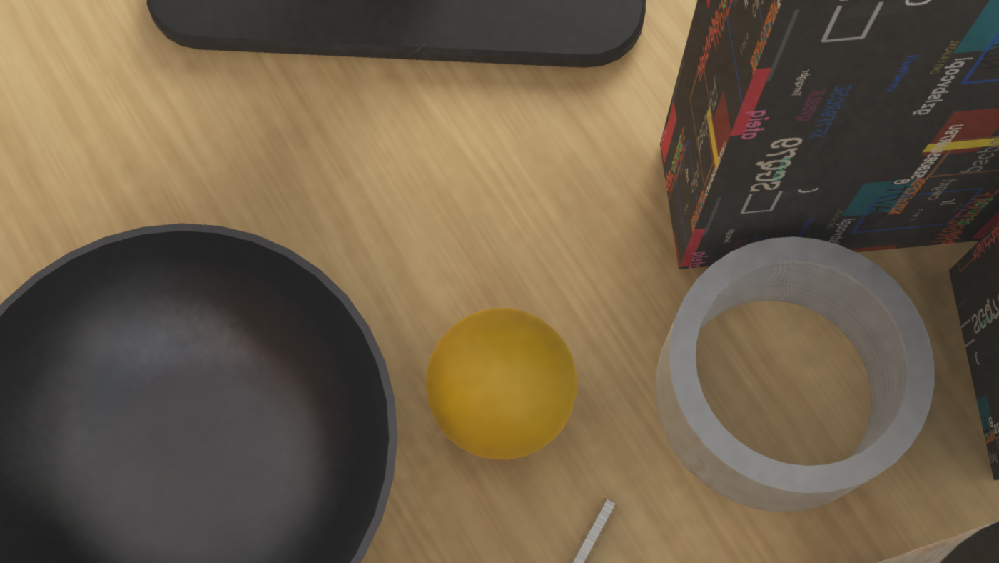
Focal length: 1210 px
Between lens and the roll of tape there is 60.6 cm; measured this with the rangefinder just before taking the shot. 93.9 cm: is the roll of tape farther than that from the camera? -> No
